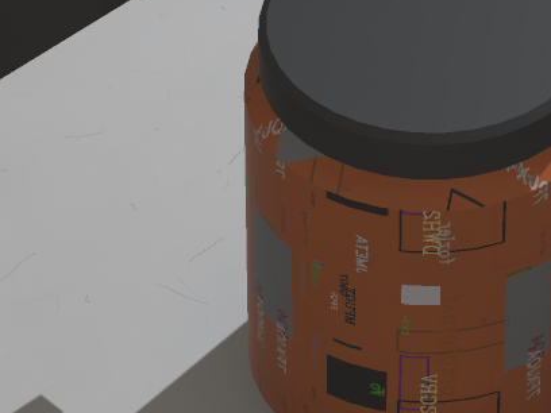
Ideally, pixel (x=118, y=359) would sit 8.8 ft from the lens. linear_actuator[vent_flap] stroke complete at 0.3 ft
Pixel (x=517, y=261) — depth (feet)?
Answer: 4.1
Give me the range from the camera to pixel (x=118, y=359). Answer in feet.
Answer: 4.4
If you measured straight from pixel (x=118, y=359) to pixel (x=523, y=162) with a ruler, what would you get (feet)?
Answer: 0.5
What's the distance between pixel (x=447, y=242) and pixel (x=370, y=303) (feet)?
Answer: 0.1
